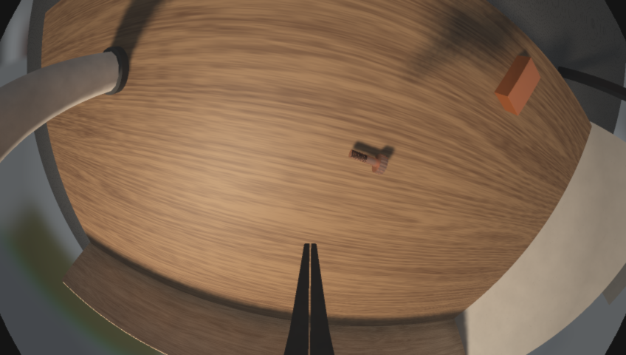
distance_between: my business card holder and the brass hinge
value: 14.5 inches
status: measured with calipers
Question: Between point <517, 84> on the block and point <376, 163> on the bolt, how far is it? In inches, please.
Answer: 10.6 inches

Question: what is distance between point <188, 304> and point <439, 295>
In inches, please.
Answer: 32.6 inches

